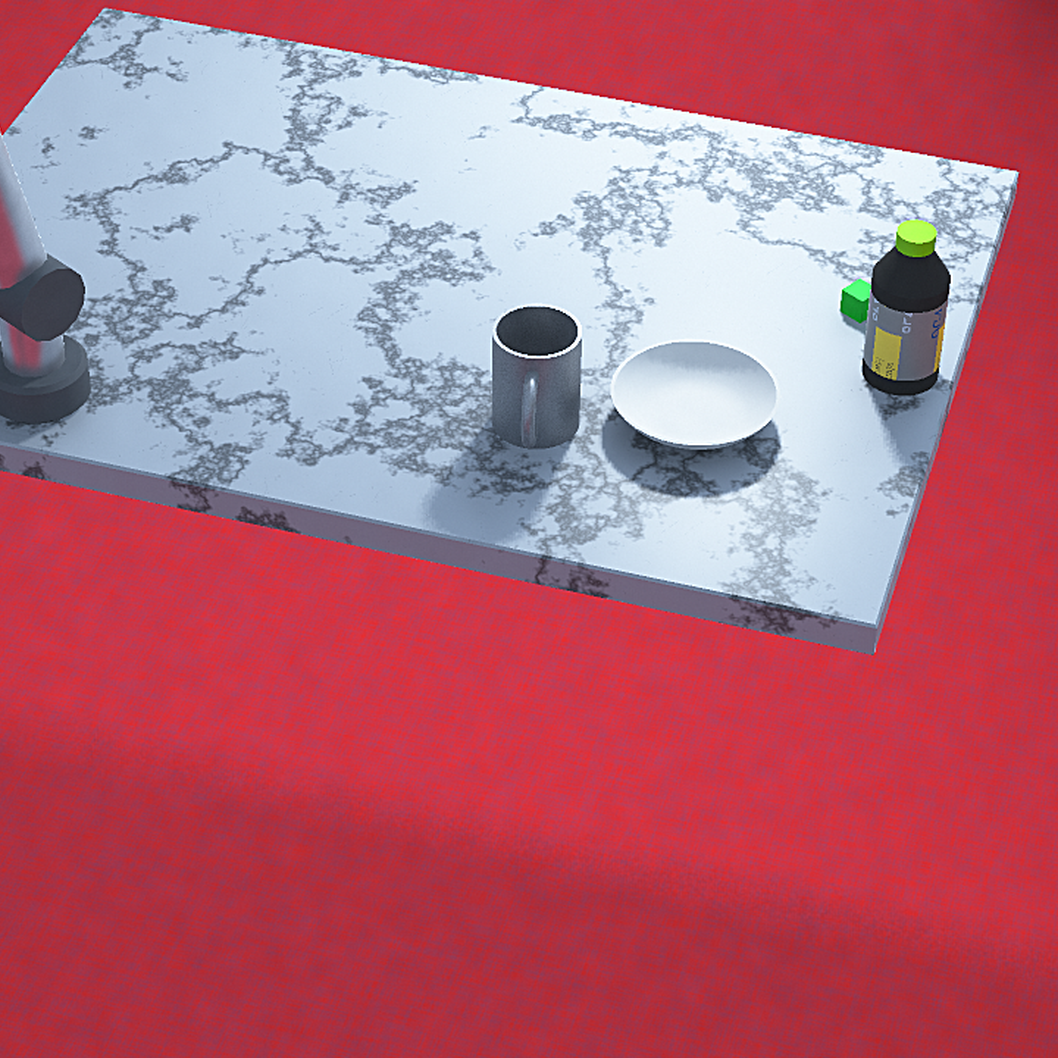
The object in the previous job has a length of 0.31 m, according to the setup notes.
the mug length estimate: 0.11 m.
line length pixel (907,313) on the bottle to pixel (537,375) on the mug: 0.29 m.
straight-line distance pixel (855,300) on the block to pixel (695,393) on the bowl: 0.17 m.
